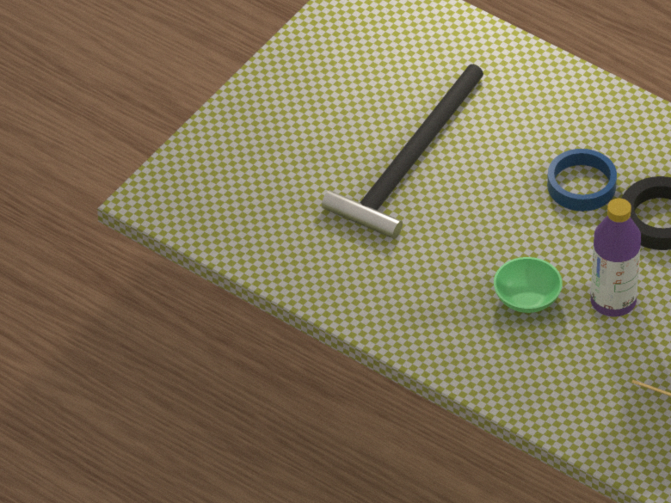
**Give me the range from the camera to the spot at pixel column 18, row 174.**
The depth is 622 cm.

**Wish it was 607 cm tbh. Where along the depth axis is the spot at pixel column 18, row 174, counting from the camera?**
About 622 cm from the camera.

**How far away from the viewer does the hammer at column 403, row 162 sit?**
I'd estimate 533 cm.

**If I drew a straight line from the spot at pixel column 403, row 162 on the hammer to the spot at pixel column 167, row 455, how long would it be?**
Looks like 74 cm.

